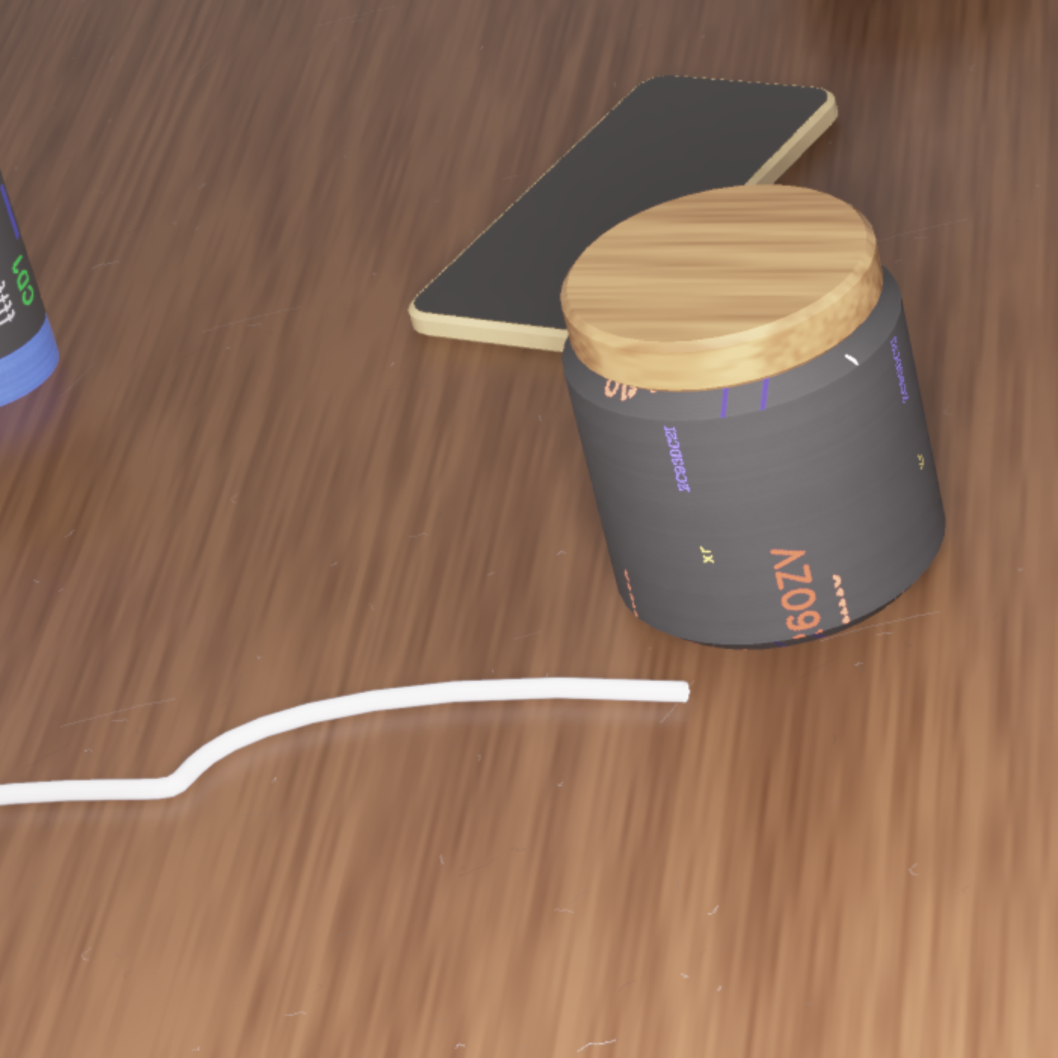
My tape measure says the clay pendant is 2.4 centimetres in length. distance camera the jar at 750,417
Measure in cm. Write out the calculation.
True size ≈ 12.3 cm
Endpoints: (697, 193), (809, 641)
Size in the image = √((809 - 697)² + (641 - 193)²) = 462 px
Focal length ≈ 4280 px
Depth = focal length × true size / size in the image = 4280 × 12.3 / 462 = 113.9 cm
